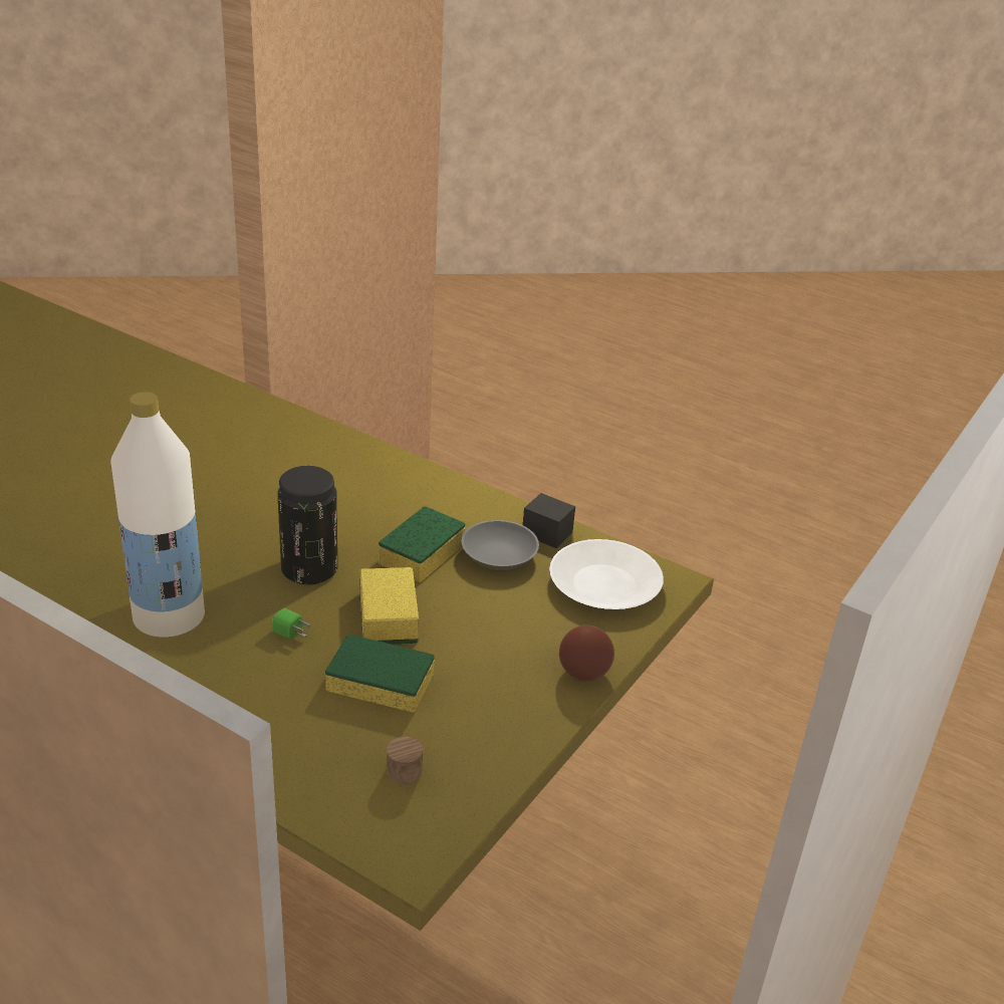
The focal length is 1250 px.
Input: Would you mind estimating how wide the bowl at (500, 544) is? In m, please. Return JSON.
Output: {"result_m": 0.1}
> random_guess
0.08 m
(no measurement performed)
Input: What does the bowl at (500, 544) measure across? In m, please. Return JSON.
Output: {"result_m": 0.1}
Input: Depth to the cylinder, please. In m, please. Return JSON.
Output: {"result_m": 1.34}
